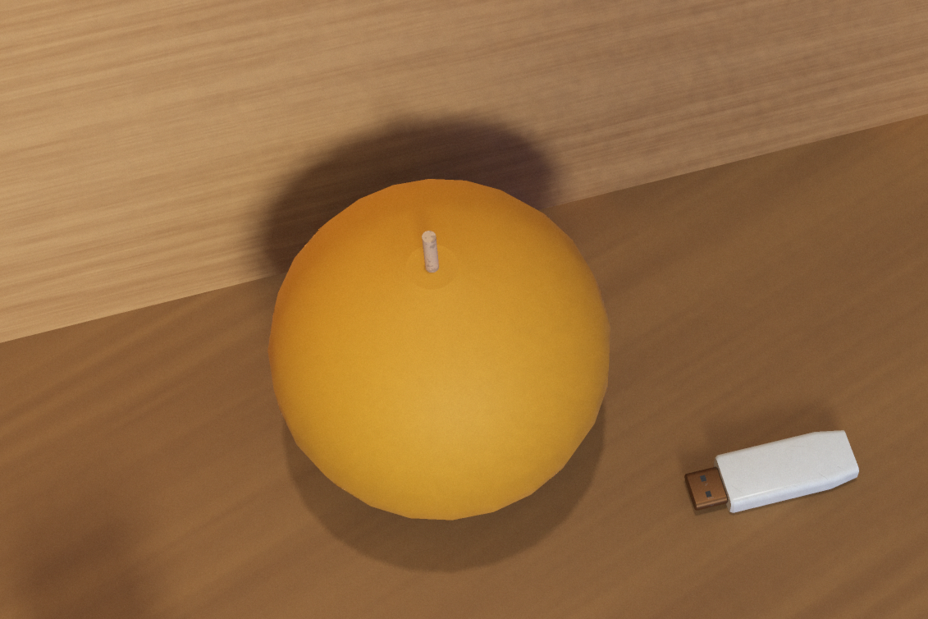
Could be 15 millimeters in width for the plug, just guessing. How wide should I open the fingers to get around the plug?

12 millimeters

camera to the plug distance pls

366 millimeters

